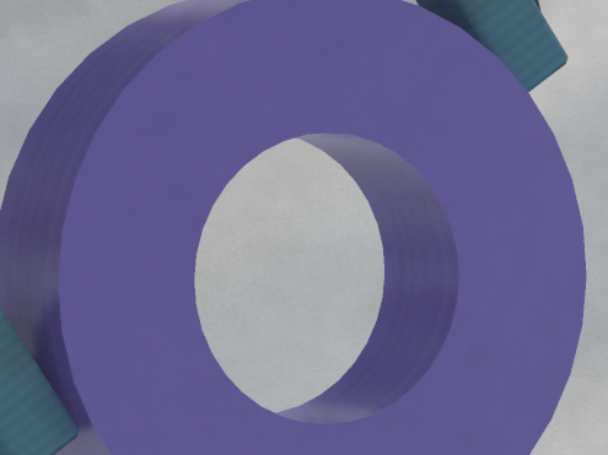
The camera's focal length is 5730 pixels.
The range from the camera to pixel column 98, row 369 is 61.6 cm.
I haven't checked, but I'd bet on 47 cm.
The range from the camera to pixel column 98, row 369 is 61.6 cm.
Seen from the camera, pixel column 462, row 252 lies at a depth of 63.4 cm.
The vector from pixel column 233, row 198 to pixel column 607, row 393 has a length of 9.6 cm.
